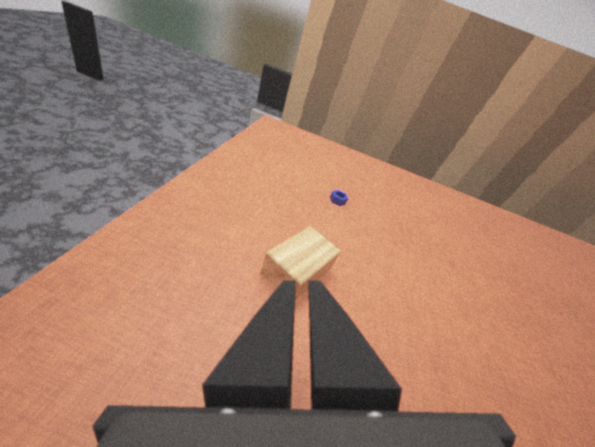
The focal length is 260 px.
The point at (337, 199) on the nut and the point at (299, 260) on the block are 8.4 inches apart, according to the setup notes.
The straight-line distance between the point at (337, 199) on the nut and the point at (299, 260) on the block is 8.4 inches.
